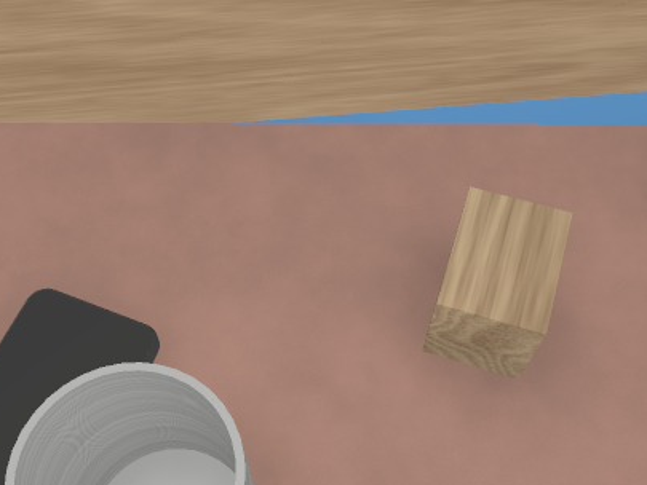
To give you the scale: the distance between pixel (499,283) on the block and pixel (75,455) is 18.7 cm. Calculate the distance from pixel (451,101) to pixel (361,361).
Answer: ~55.5 cm
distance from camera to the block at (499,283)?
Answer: ~34.3 cm
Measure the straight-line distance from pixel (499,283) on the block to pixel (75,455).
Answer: 18.7 cm
